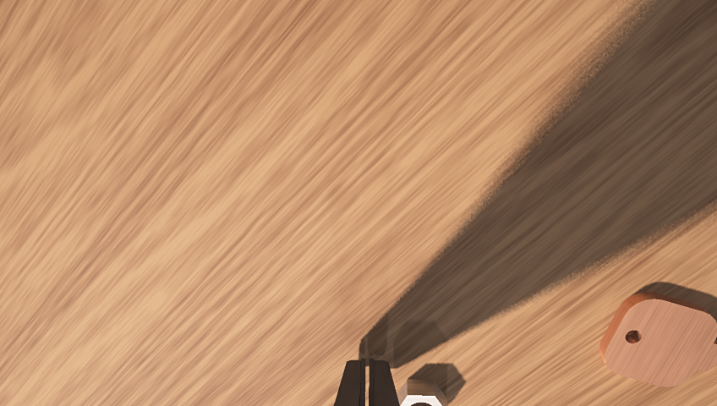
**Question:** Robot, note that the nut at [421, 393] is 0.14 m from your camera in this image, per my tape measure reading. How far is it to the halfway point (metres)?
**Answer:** 0.07 m.

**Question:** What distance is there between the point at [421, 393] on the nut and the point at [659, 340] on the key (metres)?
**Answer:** 0.068 m.

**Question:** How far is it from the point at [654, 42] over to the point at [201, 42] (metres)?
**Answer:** 0.108 m.

